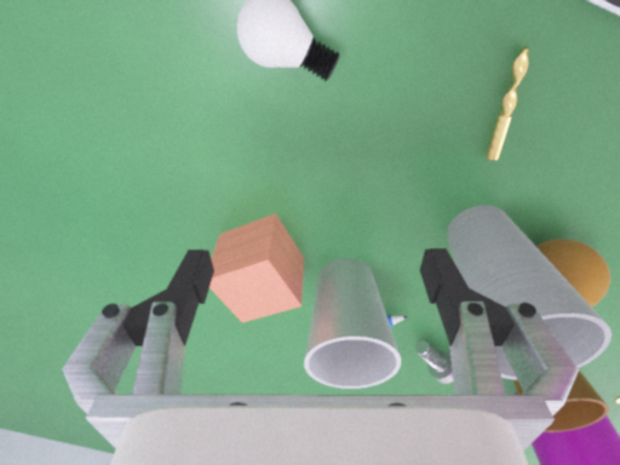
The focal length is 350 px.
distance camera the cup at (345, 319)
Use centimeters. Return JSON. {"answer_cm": 24.7}
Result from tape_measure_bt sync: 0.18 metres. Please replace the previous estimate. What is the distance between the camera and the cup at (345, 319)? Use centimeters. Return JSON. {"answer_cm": 18}
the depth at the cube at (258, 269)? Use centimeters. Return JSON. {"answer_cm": 17.7}
